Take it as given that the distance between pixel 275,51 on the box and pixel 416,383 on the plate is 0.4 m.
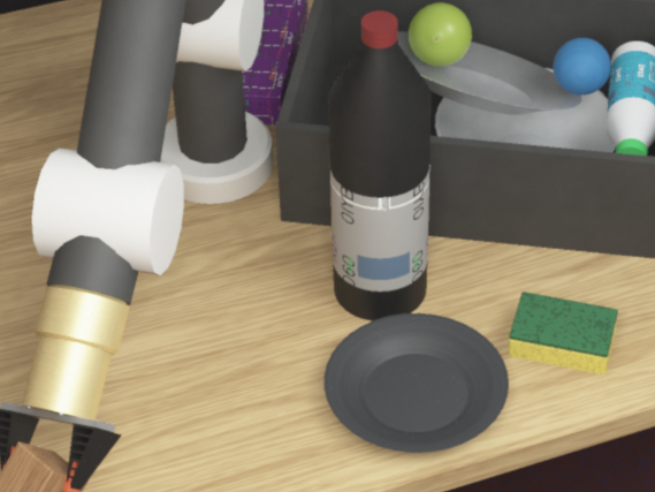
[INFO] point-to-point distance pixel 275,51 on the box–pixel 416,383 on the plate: 0.4 m
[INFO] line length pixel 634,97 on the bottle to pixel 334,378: 0.4 m
